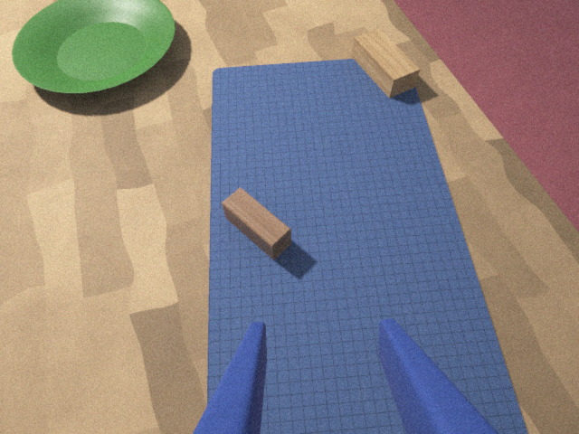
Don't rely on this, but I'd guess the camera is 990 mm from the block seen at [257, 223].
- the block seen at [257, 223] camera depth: 337 mm
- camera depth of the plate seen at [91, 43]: 490 mm
